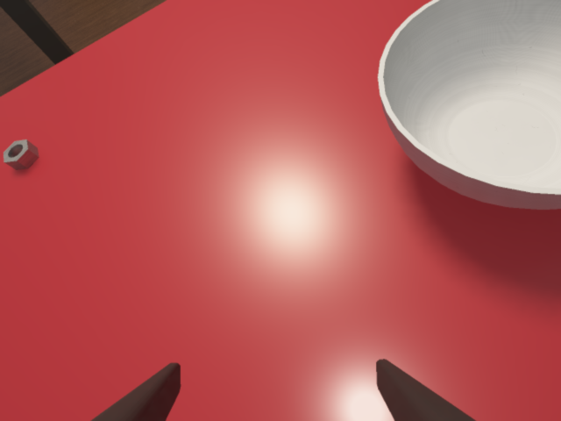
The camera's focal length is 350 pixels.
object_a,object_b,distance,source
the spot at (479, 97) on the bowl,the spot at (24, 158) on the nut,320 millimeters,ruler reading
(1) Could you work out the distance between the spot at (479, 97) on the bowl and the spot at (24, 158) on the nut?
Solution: 320 millimeters
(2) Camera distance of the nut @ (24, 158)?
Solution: 270 millimeters
